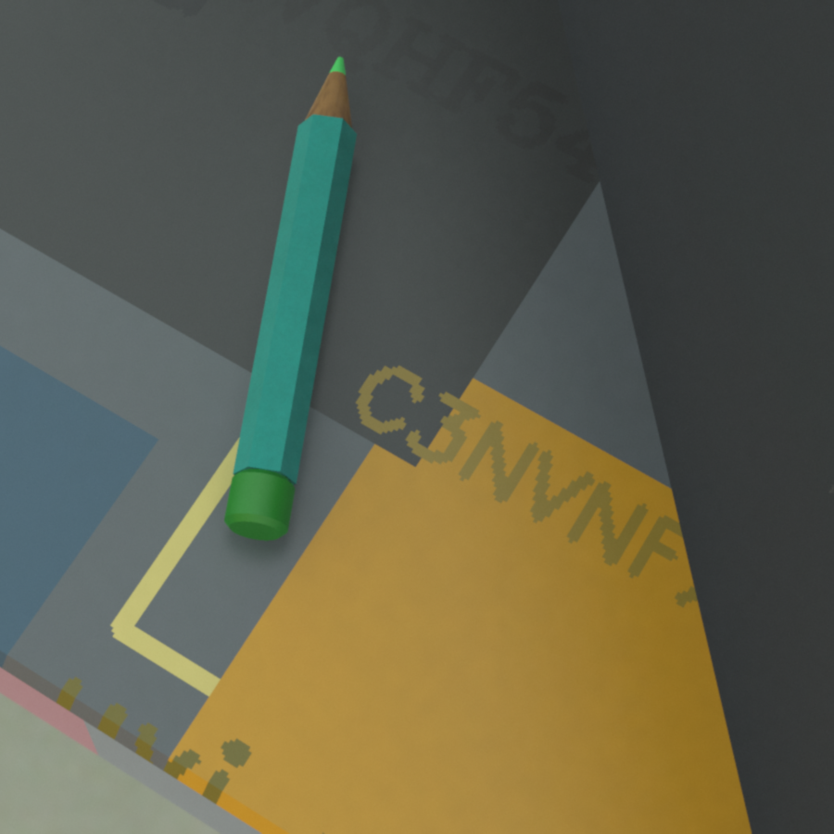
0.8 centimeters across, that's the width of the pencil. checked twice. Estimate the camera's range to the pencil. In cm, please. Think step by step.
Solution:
True size ≈ 0.8 cm (your figure)
Edge pixels: (267, 292), (326, 304)
Apparent size = √((326 - 267)² + (304 - 292)²) = 60 px
Focal length ≈ 1860 px
Depth = focal length × true size / apparent size = 1860 × 0.8 / 60 = 24.8 cm
